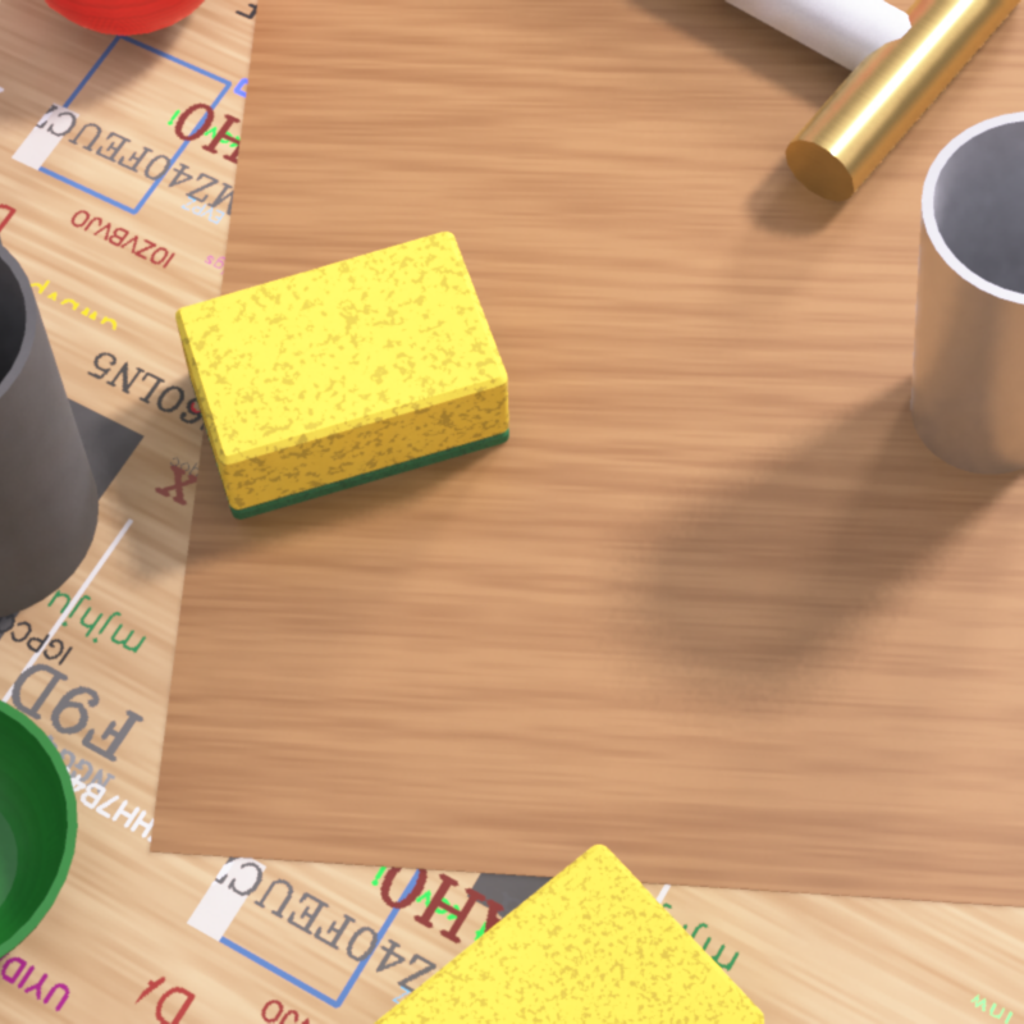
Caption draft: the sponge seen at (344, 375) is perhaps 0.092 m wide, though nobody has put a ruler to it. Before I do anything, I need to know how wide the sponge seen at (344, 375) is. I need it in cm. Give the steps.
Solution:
Depth ≈ 81.3 cm
Opposite edges: (202, 416), (490, 332)
Size in the image = sqrt((490 - 202)^2 + (416 - 332)^2) = 300 px
Focal length ≈ 2610 px
Actual size = depth * size in the image / focal length = 81.3 * 300 / 2610 = 9.3 cm
